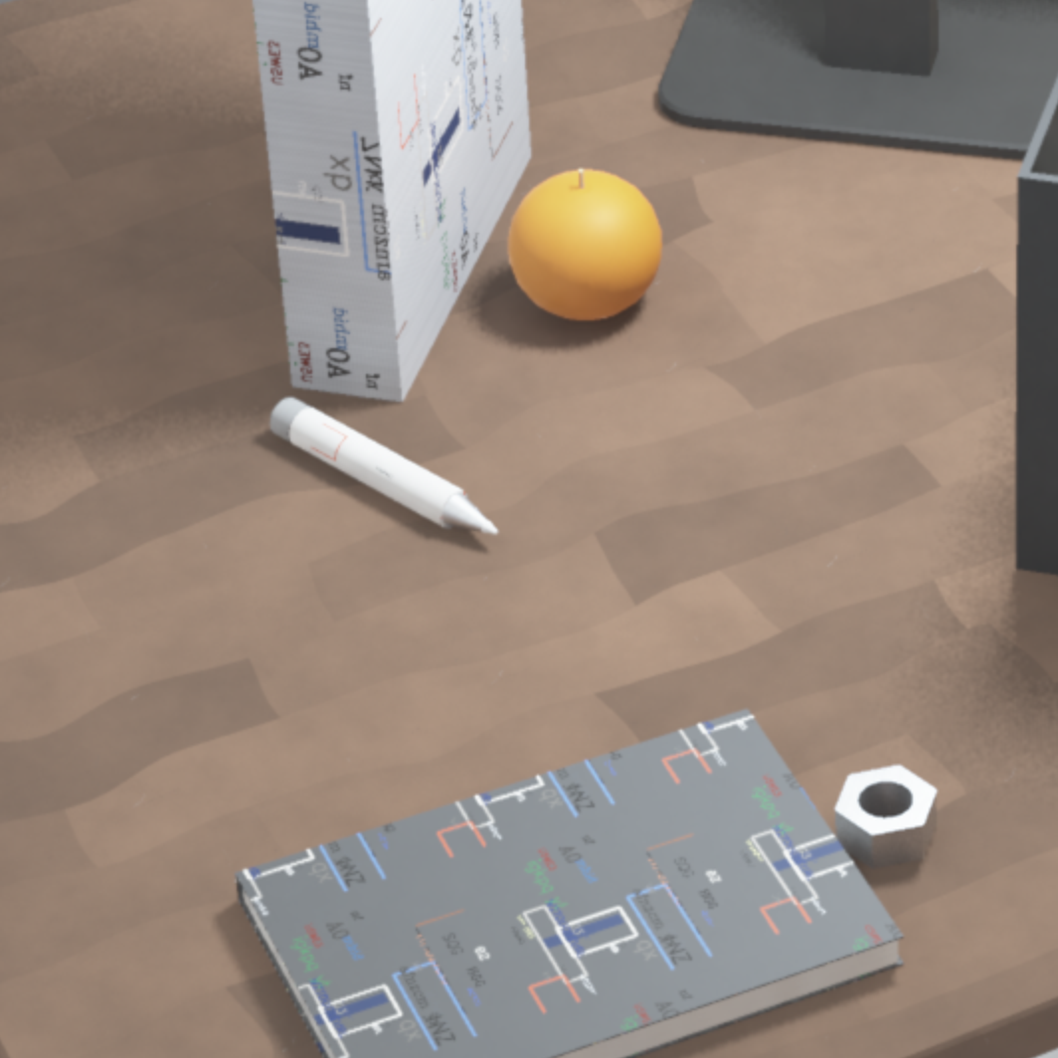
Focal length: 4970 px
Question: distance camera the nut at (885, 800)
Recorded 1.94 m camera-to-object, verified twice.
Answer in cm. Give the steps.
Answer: Depth = 194.0 cm (given)
There's nothing to calculate: the depth is 194.0 cm.
